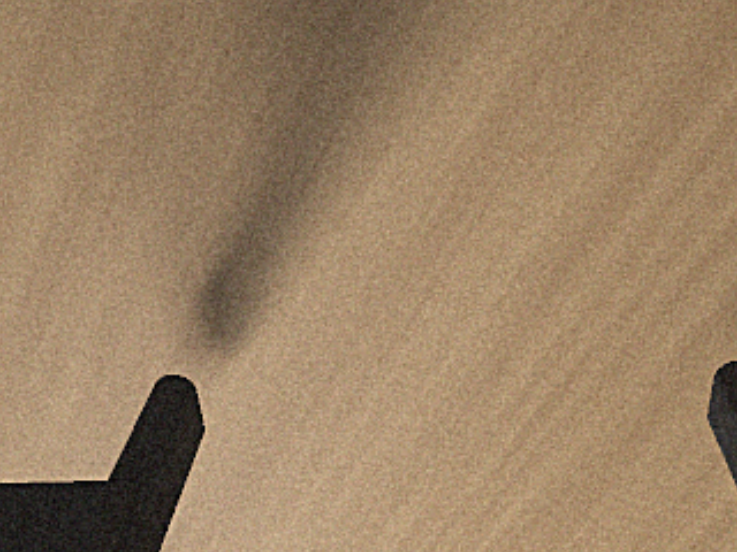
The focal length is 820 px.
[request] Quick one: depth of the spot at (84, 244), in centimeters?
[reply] around 13.6 cm
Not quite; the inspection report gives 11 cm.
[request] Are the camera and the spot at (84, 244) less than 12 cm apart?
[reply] yes
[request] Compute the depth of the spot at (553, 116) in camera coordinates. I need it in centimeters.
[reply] around 9.7 cm
